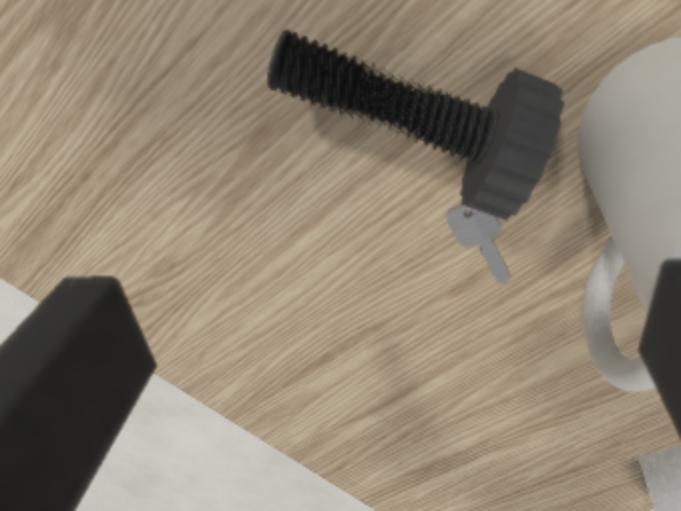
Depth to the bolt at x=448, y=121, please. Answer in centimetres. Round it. 16 centimeters
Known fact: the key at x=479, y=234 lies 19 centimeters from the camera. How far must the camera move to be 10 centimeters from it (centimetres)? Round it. 9 centimeters
